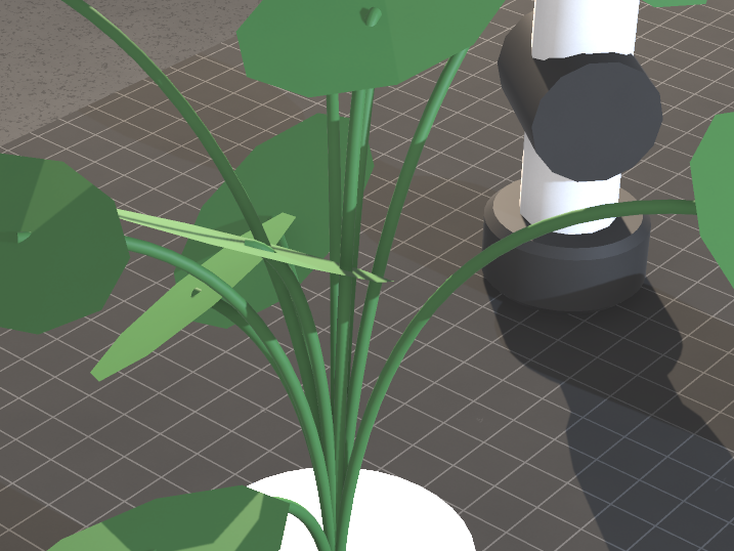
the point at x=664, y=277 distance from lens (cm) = 97.8
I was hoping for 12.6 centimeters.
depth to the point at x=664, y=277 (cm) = 97.8
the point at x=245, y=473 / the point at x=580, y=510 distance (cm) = 13.6
